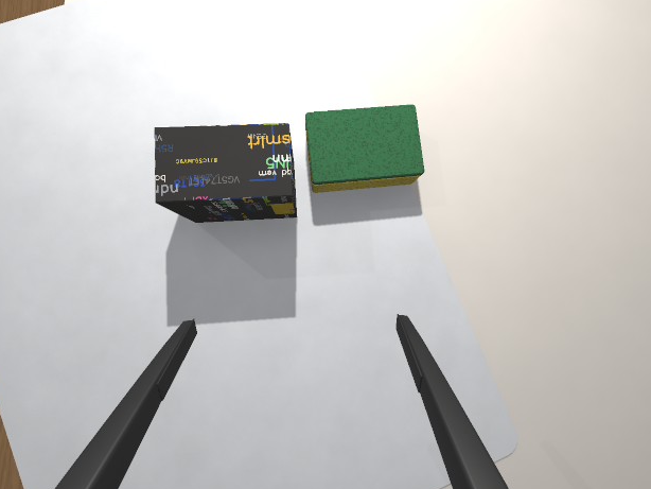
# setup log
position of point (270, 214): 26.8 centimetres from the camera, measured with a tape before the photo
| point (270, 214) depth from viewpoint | 26.8 centimetres |
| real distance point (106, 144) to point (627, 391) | 51.6 centimetres |
